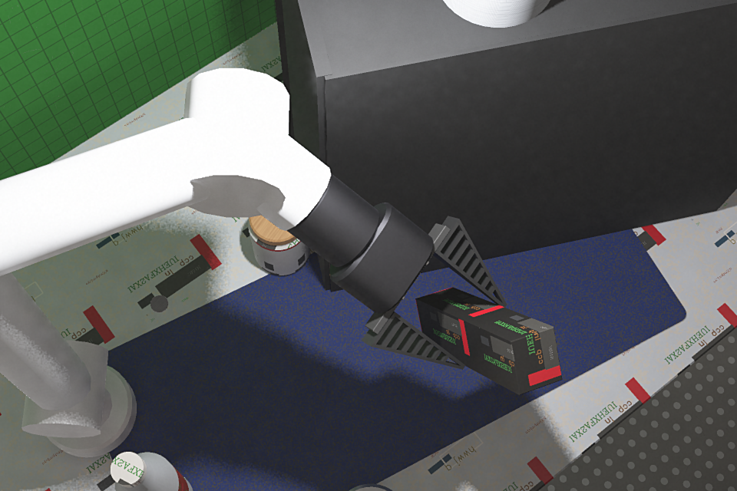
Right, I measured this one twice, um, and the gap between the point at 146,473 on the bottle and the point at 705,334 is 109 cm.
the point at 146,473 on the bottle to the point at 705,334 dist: 109 cm
